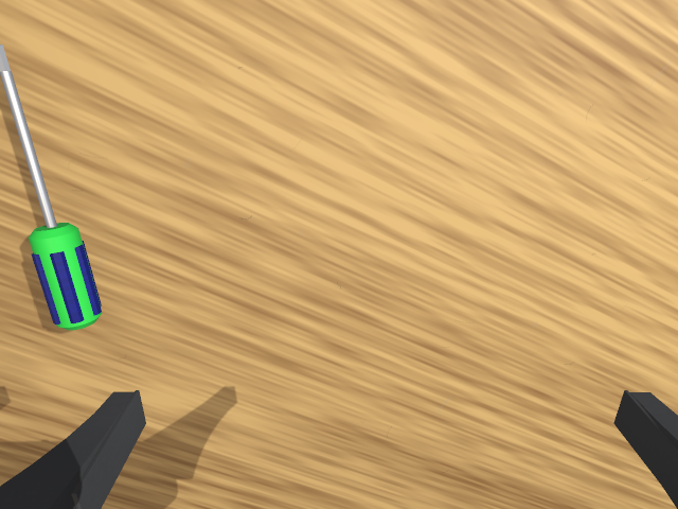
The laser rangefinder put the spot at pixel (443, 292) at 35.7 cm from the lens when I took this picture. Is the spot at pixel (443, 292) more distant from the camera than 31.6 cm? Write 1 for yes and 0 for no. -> 1
